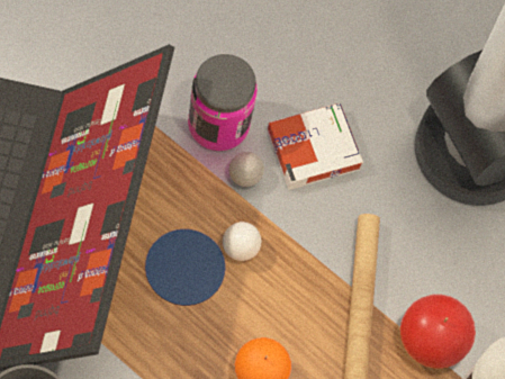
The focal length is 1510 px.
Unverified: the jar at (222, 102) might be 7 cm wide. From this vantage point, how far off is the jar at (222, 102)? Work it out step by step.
True size ≈ 6.9 cm
Edges: (192, 96), (253, 108)
Size in the image = √((253 − 192)² + (108 − 96)²) = 62 px
Distance from the camera = focal length × true size / size in the image = 1510 × 6.9 / 62 = 168.0 cm
